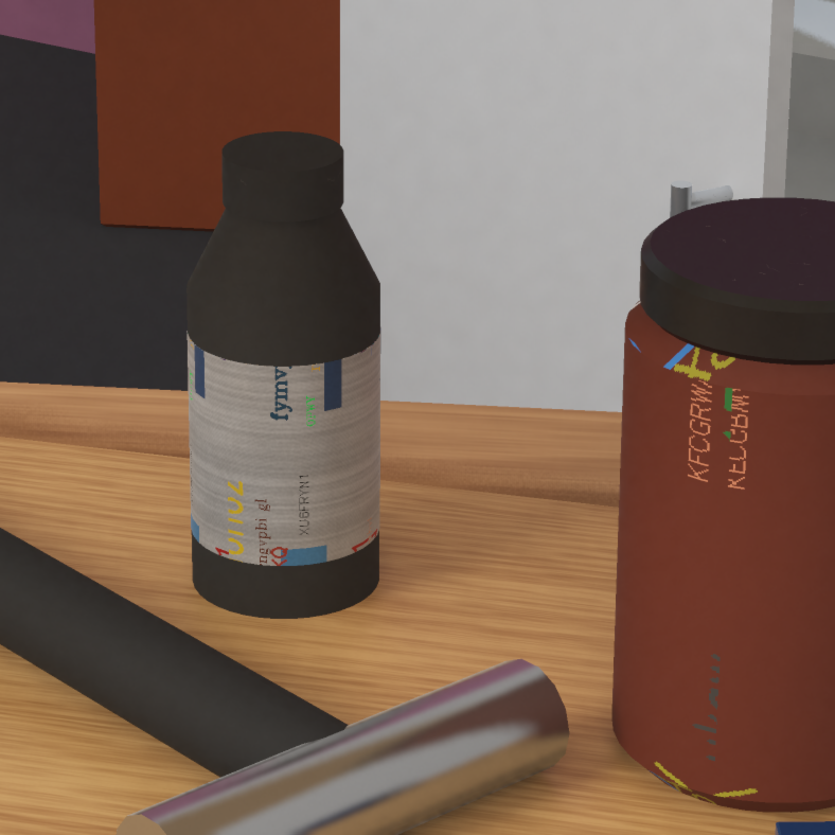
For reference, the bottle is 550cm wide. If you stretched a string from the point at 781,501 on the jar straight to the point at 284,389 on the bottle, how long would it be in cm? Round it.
15cm
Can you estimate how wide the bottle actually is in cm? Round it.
I think there's been a mix-up: it looks like 5cm, not 550cm.
